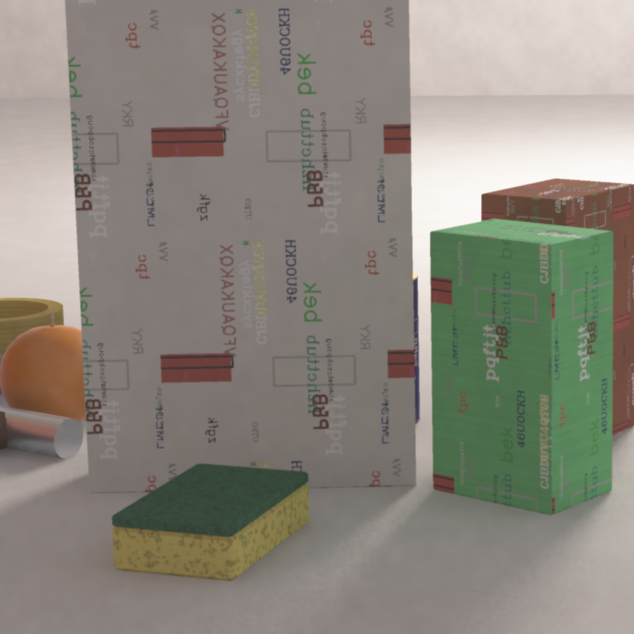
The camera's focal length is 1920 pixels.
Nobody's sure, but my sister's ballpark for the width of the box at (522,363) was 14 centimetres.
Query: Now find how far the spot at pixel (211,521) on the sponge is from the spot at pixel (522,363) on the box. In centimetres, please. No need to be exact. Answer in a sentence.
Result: The distance from the spot at pixel (522,363) on the box to the spot at pixel (211,521) on the sponge is 21 centimetres.
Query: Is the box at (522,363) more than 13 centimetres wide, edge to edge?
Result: No.
